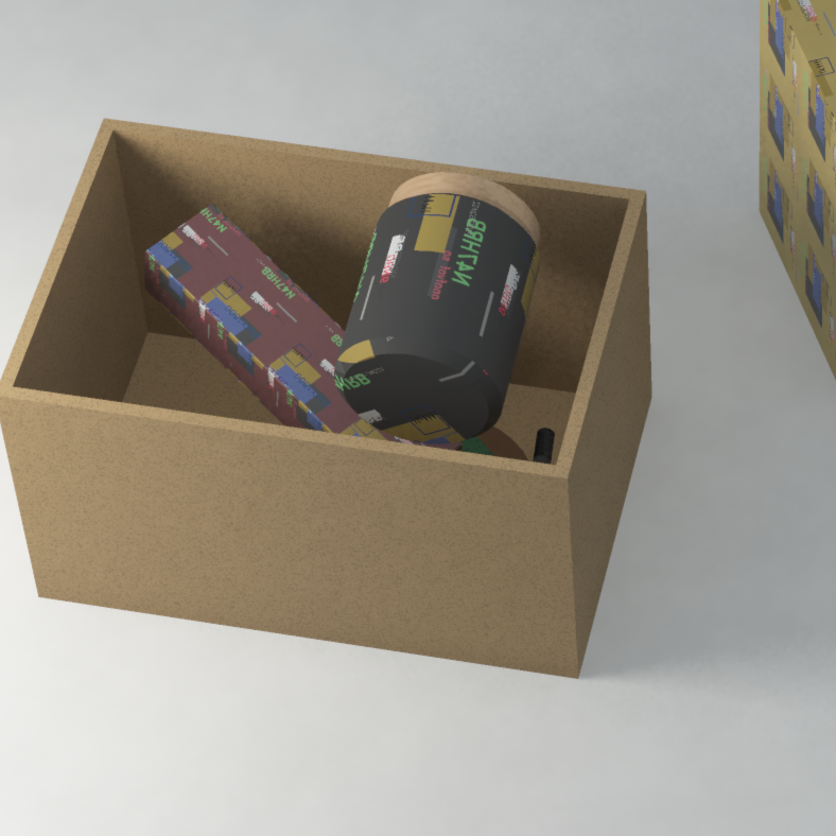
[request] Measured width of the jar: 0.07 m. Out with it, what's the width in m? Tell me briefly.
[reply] 0.07 m
